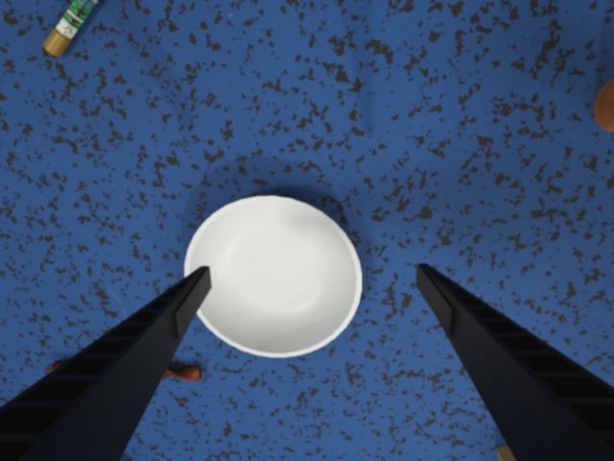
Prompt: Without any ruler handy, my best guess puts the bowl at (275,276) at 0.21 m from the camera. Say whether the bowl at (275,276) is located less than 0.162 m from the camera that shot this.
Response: No

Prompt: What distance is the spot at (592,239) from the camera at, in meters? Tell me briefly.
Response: 0.211 m, roughly.

